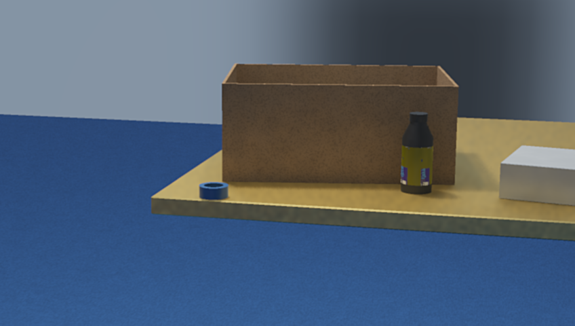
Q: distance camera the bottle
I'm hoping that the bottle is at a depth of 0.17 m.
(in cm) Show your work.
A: Physical size ≈ 13.4 cm
Edge pixels: (416, 194), (418, 112)
Size in pixels = √((418 - 416)² + (194 - 112)²) = 82 px
Focal length ≈ 1120 px
Distance from the camera = focal length × physical size / size in pixels = 1120 × 13.4 / 82 = 183.0 cm
